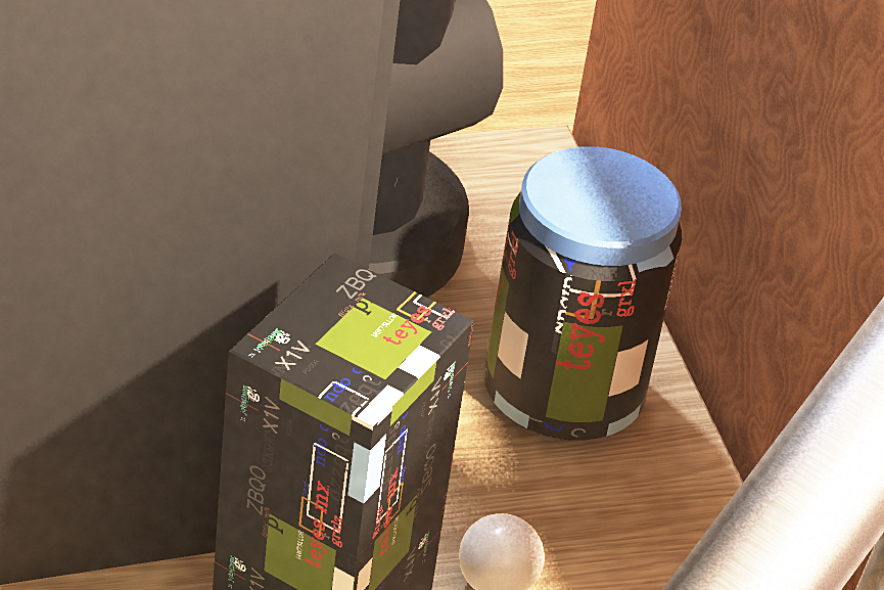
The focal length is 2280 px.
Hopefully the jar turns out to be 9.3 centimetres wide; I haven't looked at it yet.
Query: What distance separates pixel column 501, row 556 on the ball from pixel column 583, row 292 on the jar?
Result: As the crow flies, pixel column 501, row 556 on the ball to pixel column 583, row 292 on the jar is 13.4 centimetres.
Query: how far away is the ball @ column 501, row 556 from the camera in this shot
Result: The ball @ column 501, row 556 is at a depth of 105 centimetres.
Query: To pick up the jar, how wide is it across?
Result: Width-wise, the jar comes in at 8.2 centimetres.
